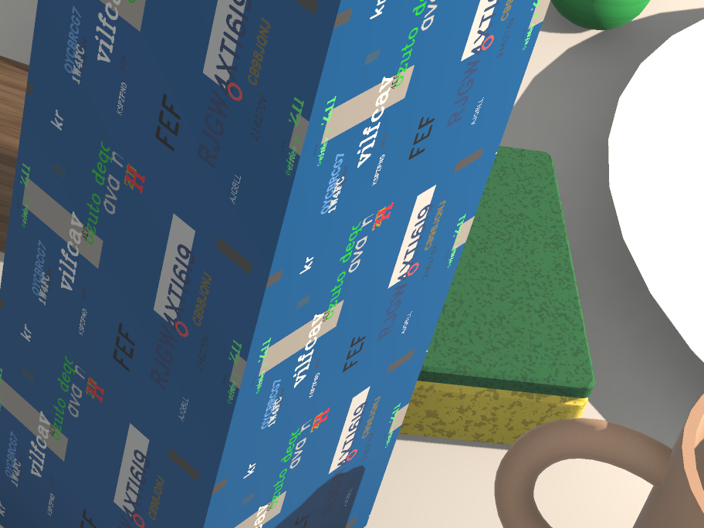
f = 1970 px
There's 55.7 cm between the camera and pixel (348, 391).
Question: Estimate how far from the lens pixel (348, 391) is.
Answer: The z-distance from the camera to pixel (348, 391) is 55.7 cm.

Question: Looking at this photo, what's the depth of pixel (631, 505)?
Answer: The distance from the camera to pixel (631, 505) is 67.6 cm.

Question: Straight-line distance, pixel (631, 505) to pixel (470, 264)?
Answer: From pixel (631, 505) to pixel (470, 264) it is 10 cm.

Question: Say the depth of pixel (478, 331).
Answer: The camera is separated from pixel (478, 331) by 66.9 cm.

